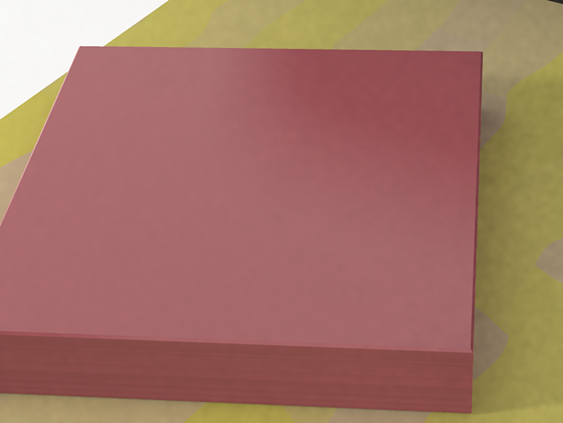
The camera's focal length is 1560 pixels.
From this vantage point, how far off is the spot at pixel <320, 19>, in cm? roughly 67.6 cm
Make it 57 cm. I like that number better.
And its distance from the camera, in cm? roughly 67.6 cm
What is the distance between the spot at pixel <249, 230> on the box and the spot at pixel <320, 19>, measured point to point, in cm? roughly 18.9 cm
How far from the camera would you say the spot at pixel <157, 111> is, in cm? roughly 57.4 cm
